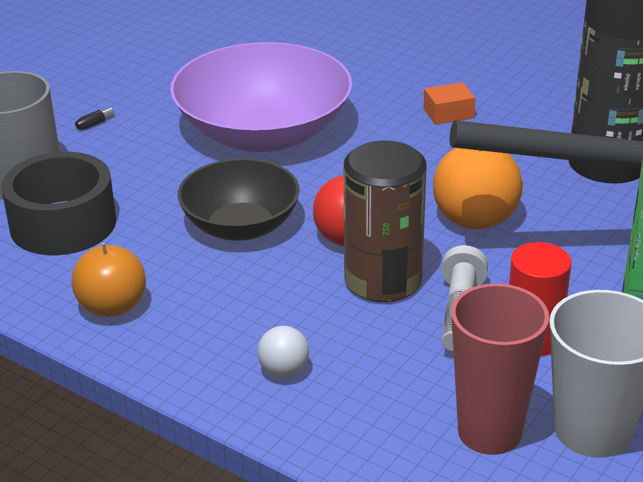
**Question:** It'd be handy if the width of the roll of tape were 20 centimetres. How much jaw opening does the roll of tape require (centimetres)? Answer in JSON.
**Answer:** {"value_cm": 9.3}

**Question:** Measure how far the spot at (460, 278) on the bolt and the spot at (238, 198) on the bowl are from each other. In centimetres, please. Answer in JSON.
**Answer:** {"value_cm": 24.6}

